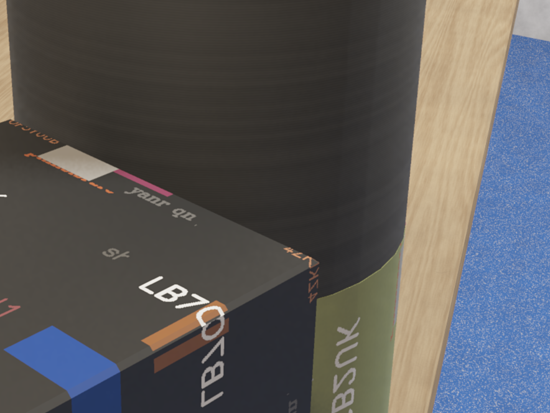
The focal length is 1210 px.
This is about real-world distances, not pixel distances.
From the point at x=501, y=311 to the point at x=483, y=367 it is 7 inches.
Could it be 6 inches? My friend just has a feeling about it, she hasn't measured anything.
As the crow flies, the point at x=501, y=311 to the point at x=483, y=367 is 7 inches.
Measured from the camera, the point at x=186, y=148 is 9 inches away.
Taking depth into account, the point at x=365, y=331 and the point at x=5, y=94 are 21 inches apart.
